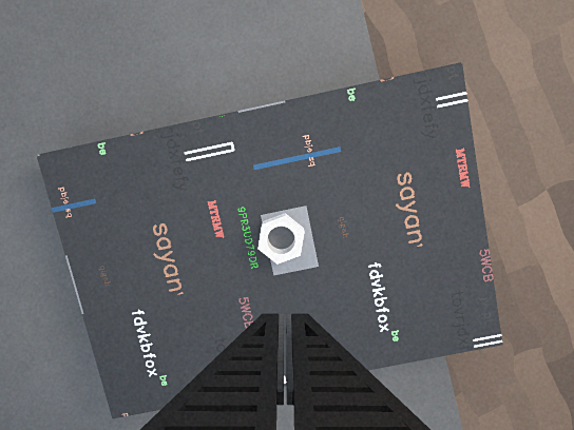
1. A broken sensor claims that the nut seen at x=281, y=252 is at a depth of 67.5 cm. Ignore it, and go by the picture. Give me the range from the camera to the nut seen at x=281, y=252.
About 17.7 cm
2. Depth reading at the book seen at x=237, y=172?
About 17.8 cm
